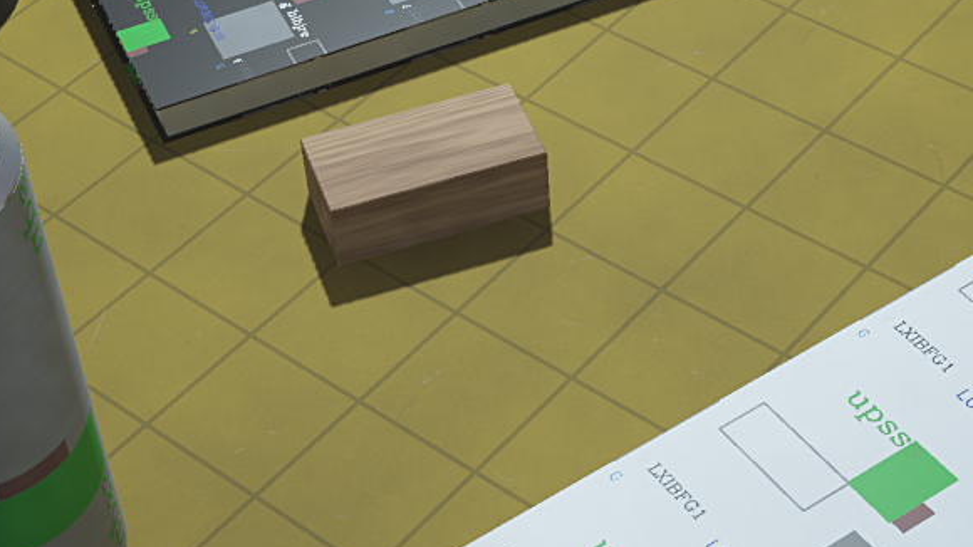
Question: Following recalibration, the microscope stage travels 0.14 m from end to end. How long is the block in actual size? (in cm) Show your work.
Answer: Distance ≈ 61.2 cm
Opposite edges: (313, 204), (540, 141)
Apparent size = √((540 − 313)² + (204 − 141)²) = 236 px
Focal length ≈ 2240 px
True size = distance × apparent size ÷ focal length = 61.2 × 236 ÷ 2240 = 6.4 cm
